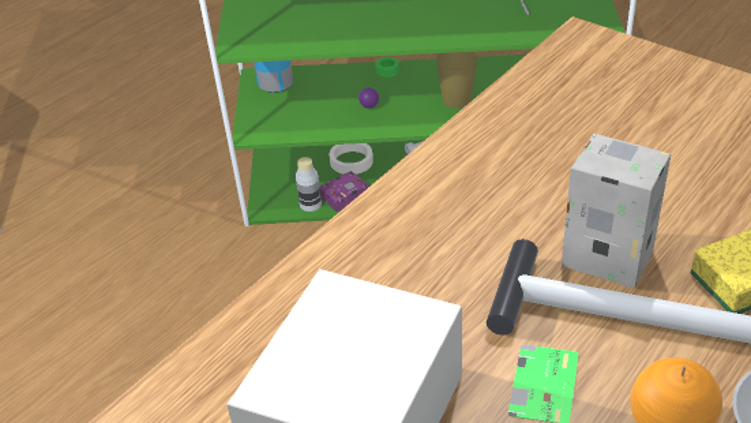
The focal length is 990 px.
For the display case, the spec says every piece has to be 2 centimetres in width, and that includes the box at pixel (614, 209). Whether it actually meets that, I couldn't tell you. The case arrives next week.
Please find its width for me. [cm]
8.7
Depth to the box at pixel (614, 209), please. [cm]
92.2
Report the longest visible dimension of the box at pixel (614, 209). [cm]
13.3
